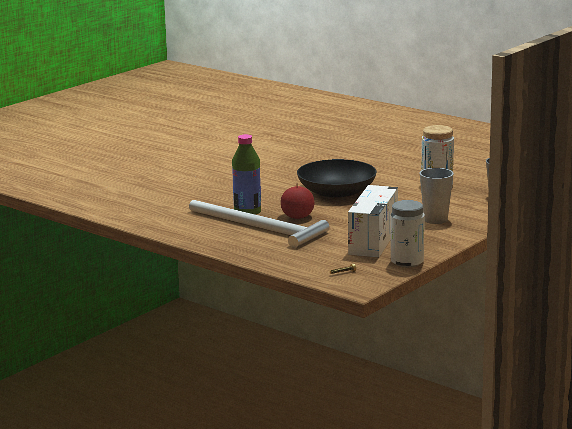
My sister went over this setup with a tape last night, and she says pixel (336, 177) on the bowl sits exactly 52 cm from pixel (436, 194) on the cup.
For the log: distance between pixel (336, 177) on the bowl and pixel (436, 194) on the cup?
From what you told me, 52 cm.

